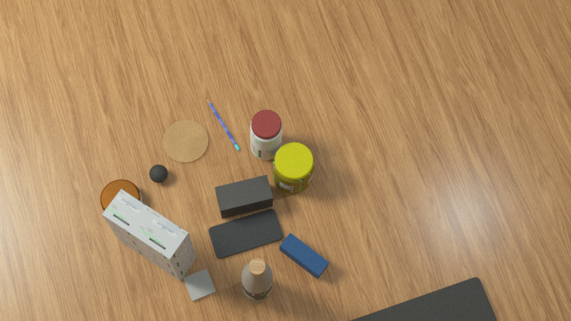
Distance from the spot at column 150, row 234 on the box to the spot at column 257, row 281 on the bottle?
Around 0.7ft
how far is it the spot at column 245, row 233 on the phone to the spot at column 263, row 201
Around 0.3ft
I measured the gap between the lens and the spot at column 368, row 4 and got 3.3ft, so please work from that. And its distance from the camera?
3.3ft
